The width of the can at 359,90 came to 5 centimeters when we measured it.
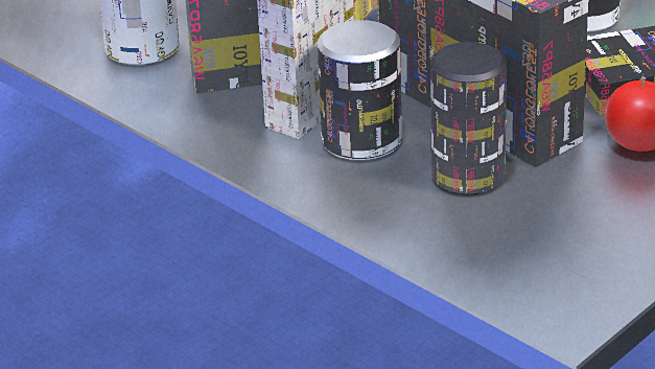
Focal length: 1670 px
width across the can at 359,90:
5 centimeters
